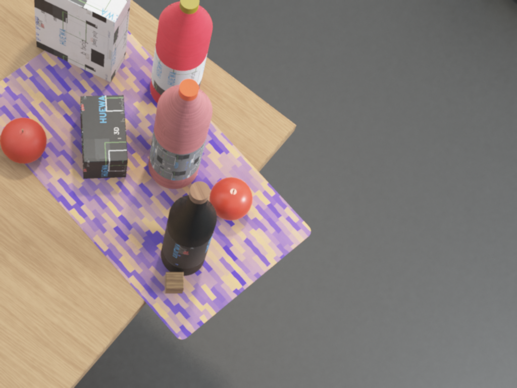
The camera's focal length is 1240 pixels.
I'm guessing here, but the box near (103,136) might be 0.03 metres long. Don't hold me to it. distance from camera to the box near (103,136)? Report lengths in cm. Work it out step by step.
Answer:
Actual size ≈ 14.0 cm
Edges: (101, 95), (105, 177)
Apparent size = √((105 - 101)² + (177 - 95)²) = 82 px
Distance = focal length · actual size / apparent size = 1240 · 14.0 / 82 = 211.7 cm
